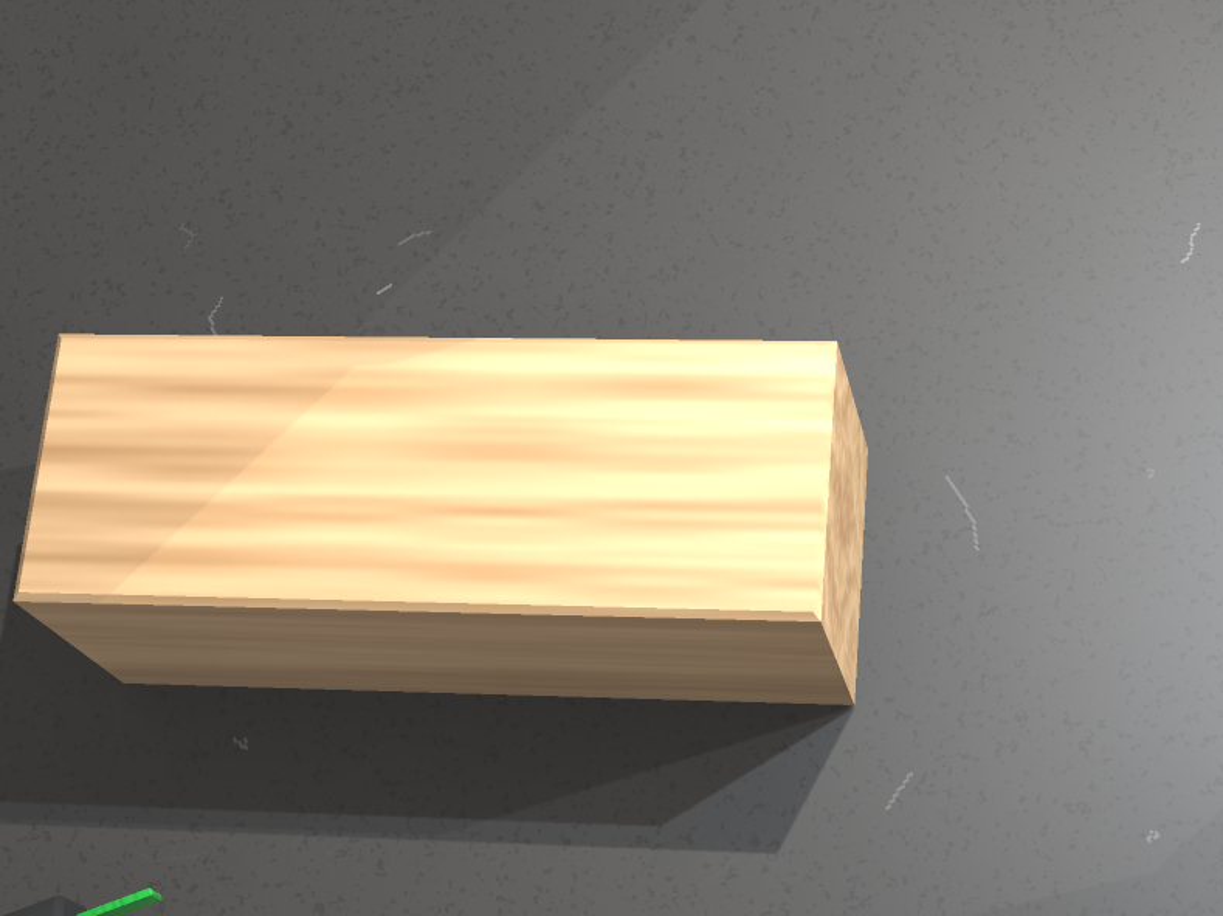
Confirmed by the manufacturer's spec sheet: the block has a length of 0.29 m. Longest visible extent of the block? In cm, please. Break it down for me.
Physical span ≈ 29.0 cm (given)
So the length is 29.0 cm.
